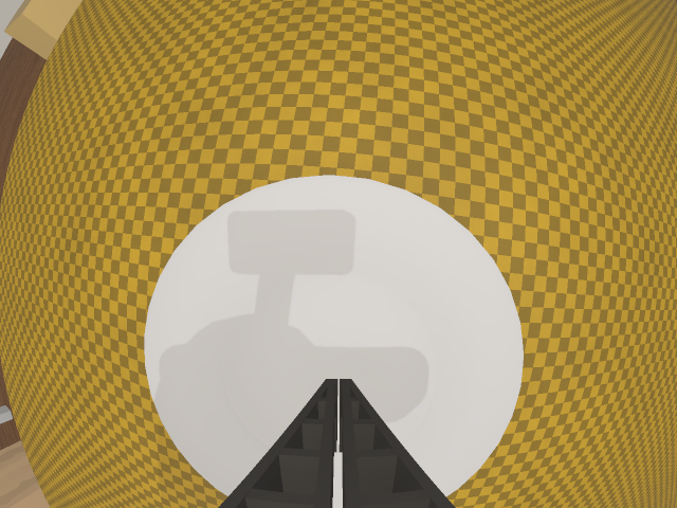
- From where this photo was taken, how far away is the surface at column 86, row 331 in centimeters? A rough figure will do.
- 16cm.
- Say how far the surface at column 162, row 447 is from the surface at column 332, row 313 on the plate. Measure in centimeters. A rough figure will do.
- 17cm.
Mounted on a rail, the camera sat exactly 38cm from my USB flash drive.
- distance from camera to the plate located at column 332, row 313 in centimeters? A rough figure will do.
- 15cm.
